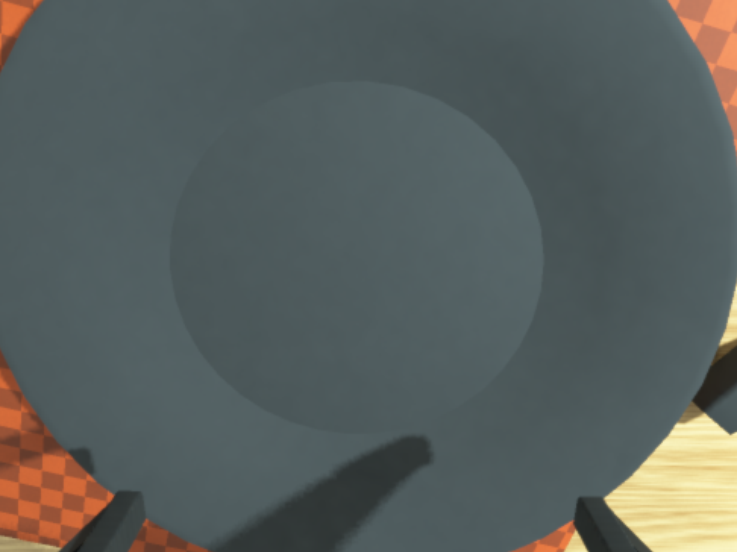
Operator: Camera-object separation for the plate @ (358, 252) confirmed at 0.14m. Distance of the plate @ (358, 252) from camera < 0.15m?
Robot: Yes
